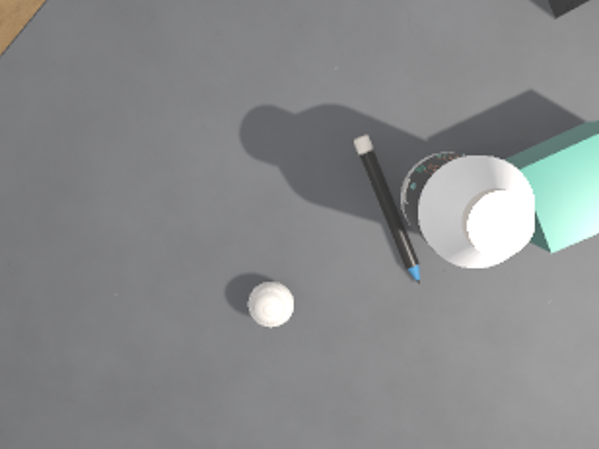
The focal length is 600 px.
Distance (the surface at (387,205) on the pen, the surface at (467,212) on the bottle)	13 centimetres
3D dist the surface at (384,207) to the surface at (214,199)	11.6 centimetres
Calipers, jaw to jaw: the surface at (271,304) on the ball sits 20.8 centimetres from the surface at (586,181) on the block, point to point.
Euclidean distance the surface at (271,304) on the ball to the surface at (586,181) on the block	20.8 centimetres
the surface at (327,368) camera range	43.8 centimetres
